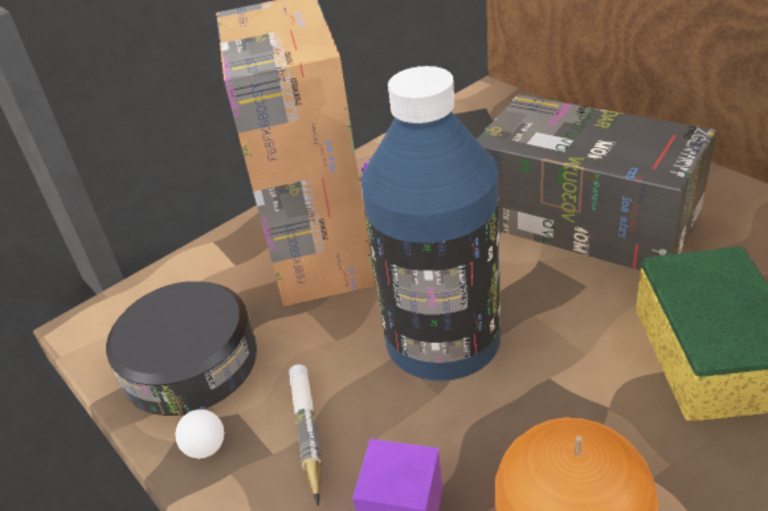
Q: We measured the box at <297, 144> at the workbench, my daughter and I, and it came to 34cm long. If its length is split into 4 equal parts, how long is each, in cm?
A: 8.5 cm
